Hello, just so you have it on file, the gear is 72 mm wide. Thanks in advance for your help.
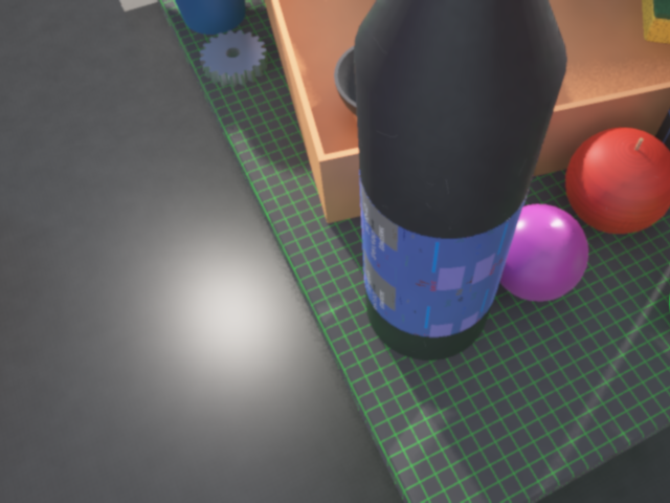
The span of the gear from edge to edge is 72 mm.
